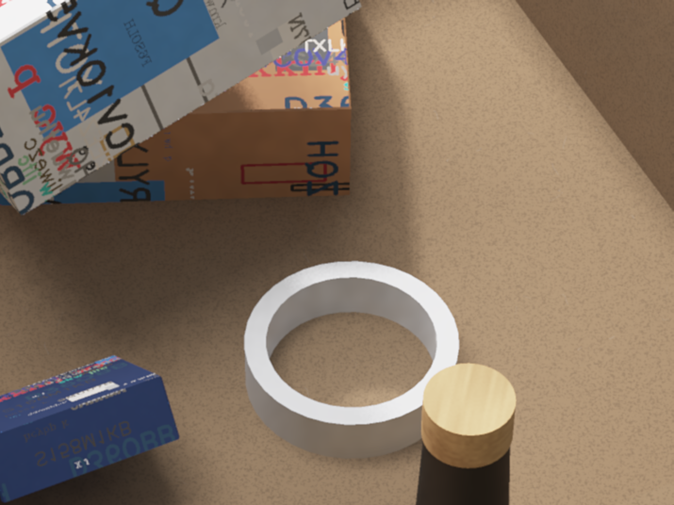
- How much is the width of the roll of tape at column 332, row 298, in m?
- 0.1 m
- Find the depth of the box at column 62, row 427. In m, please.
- 1.3 m
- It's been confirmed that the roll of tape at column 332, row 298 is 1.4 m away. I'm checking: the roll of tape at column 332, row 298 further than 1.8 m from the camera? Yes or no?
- No
